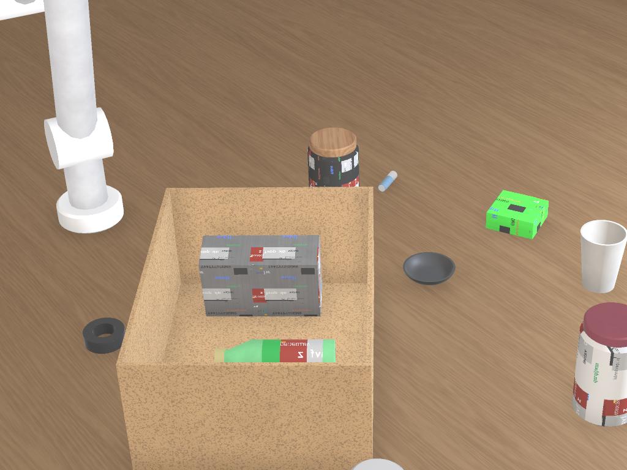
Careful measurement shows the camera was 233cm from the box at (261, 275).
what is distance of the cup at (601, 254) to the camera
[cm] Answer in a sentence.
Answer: The cup at (601, 254) has a depth from the camera of 237cm.
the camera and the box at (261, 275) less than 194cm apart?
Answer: no
